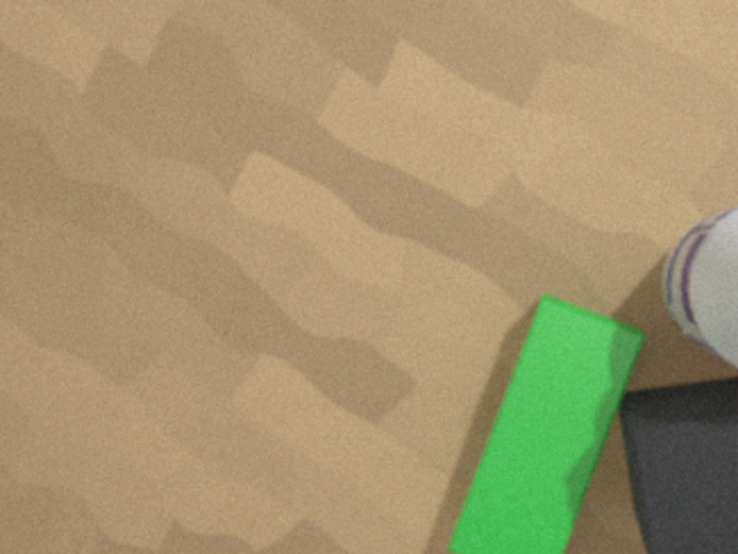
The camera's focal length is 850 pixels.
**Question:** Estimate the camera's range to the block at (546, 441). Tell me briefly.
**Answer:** 29.1cm, roughly.

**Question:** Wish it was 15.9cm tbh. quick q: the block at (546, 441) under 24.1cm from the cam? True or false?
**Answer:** False

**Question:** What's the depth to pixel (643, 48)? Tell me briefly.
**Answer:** Pixel (643, 48) sits about 31.3cm away.

